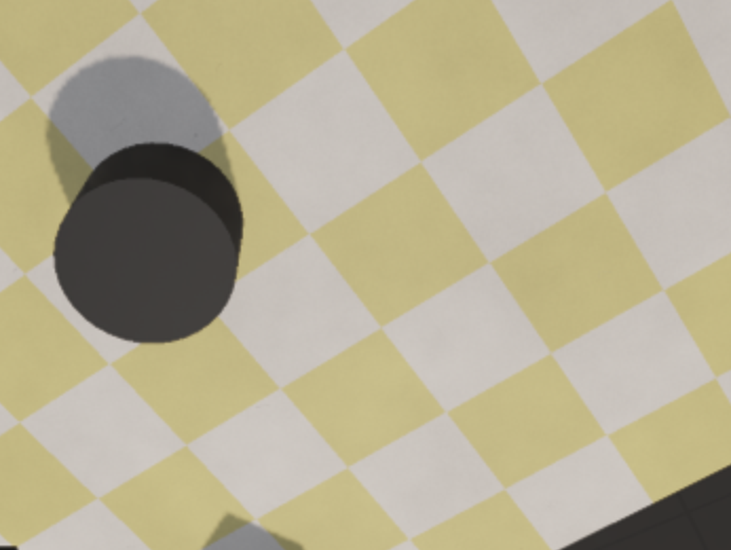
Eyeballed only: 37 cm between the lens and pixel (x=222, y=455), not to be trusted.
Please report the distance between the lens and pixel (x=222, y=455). The depth is 26.7 cm.
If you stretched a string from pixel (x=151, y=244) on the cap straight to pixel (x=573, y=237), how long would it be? Close to 10.9 cm.
